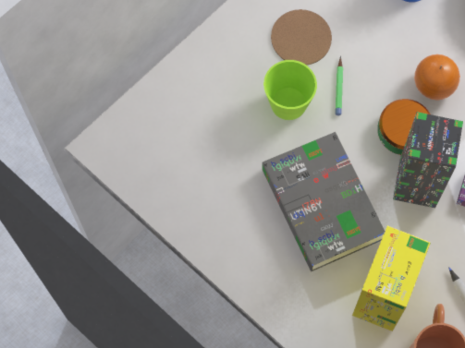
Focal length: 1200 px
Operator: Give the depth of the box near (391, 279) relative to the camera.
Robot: Around 164 cm.
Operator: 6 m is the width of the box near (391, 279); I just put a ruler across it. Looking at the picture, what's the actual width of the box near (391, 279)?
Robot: About 6 cm, going by the photo. Is 6 m a typo?
